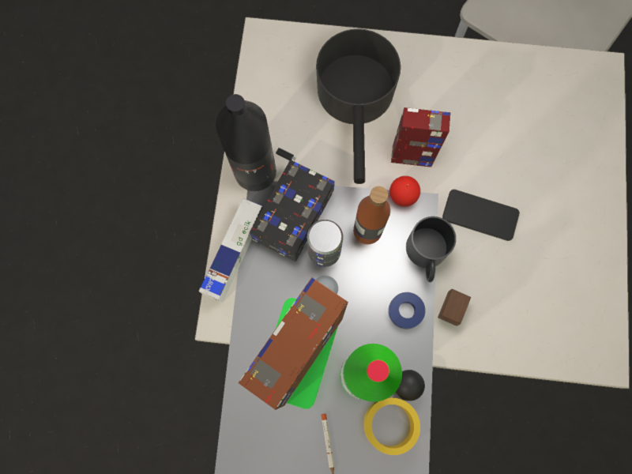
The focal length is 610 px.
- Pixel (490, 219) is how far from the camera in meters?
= 1.23
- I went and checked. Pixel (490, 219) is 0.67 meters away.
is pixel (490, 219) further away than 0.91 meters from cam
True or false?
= false
